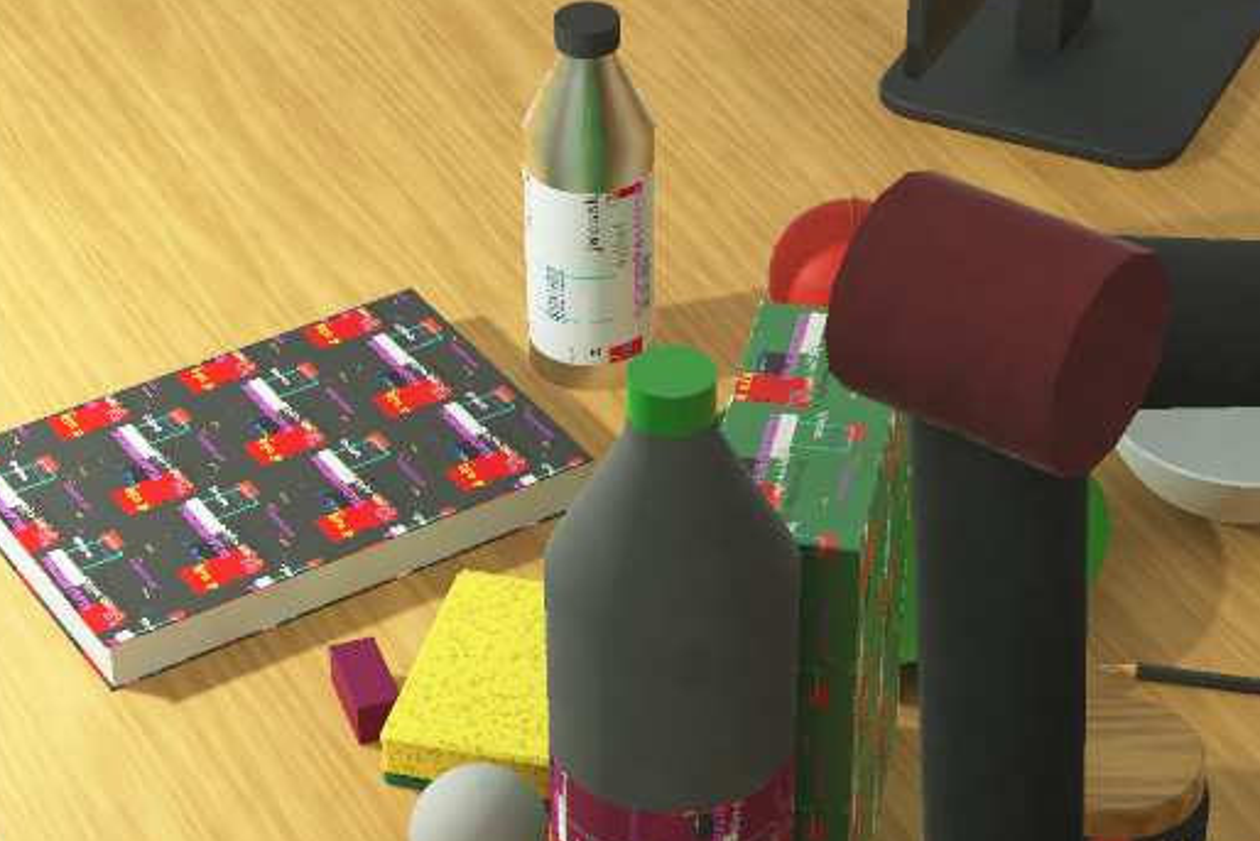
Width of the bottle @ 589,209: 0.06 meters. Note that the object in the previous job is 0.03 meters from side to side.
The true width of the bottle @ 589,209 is 0.06 meters.
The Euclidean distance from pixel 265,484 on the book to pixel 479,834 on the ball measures 0.28 meters.
